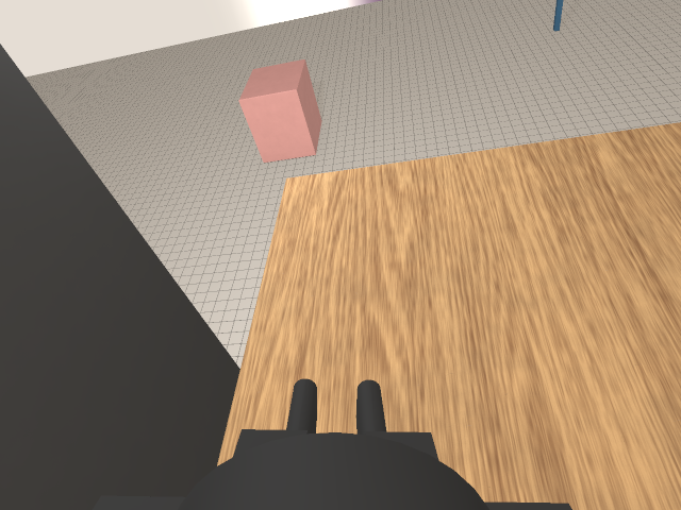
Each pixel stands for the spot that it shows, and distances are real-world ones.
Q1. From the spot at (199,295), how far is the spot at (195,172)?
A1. 1.037 metres

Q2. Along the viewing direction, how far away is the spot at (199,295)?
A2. 1.945 metres

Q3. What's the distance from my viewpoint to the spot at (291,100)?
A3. 2.294 metres

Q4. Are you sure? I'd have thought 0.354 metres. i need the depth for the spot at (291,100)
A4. 2.294 metres

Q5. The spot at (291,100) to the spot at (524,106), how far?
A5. 1.263 metres

